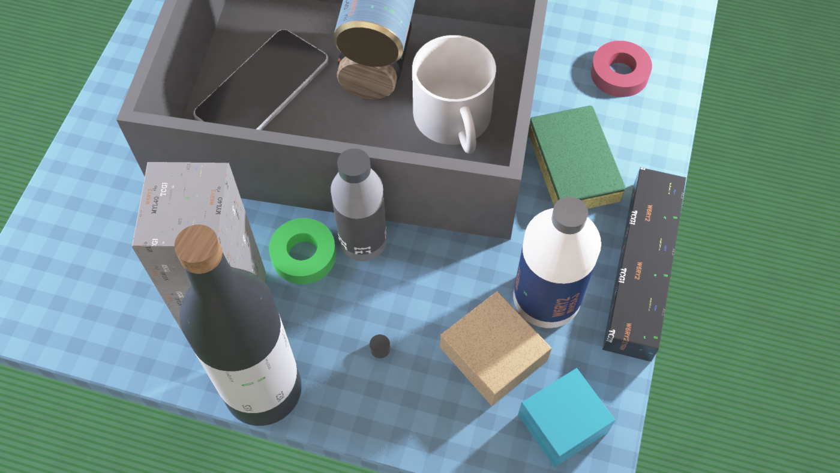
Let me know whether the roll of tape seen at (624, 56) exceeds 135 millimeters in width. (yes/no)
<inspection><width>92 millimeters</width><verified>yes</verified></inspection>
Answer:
No
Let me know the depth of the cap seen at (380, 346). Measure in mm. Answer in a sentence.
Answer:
Relative to the camera, the cap seen at (380, 346) sits at a depth of 1275 millimeters.
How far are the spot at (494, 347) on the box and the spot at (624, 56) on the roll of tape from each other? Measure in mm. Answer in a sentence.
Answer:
The direct distance between the spot at (494, 347) on the box and the spot at (624, 56) on the roll of tape works out to 568 millimeters.
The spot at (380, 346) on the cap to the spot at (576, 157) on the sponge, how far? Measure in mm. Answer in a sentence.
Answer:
As the crow flies, the spot at (380, 346) on the cap to the spot at (576, 157) on the sponge is 412 millimeters.
